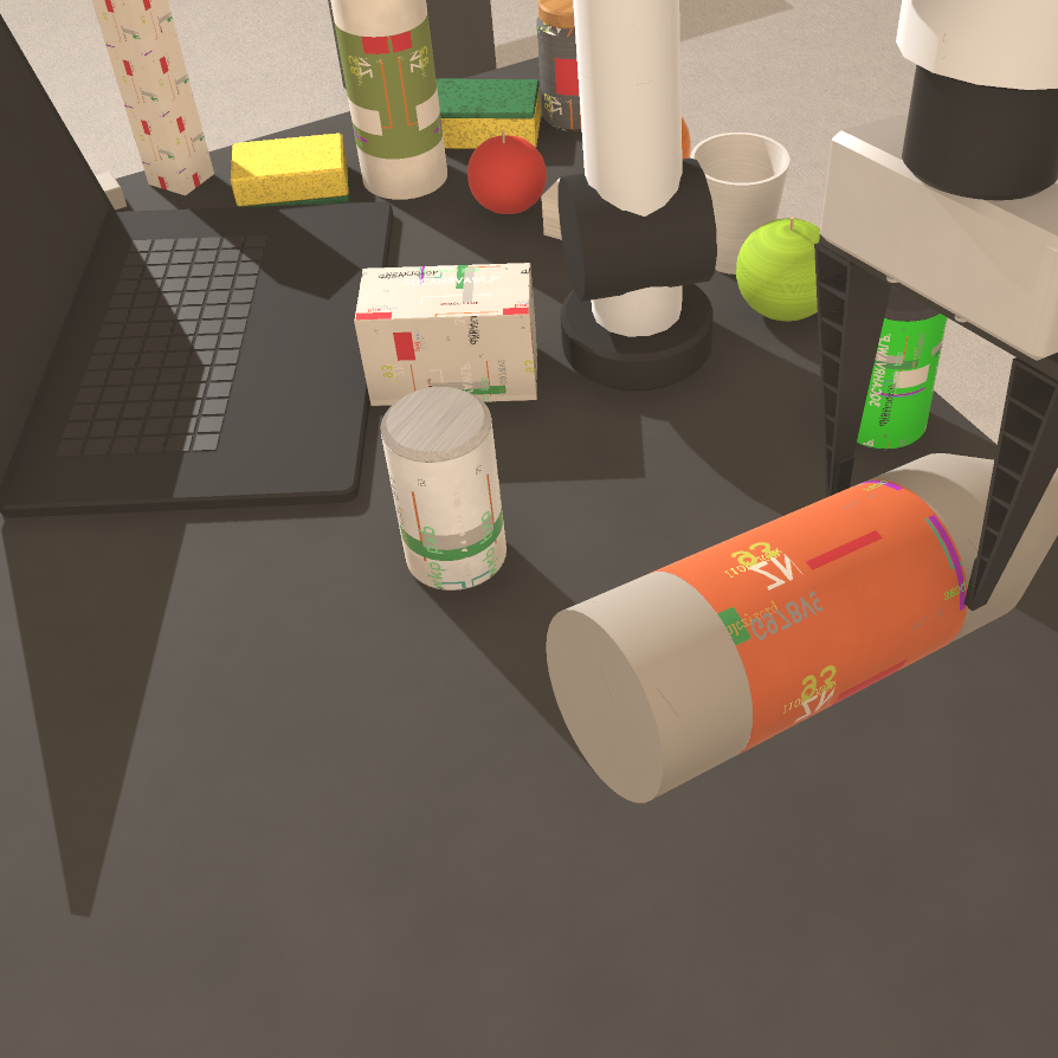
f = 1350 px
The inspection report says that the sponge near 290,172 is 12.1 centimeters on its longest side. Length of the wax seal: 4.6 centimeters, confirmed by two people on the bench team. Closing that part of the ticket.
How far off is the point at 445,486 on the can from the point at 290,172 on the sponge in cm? 59.8 centimeters.
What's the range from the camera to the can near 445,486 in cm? 97.5 centimeters.
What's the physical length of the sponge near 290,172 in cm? 12.1 centimeters.
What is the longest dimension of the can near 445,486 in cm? 16 centimeters.
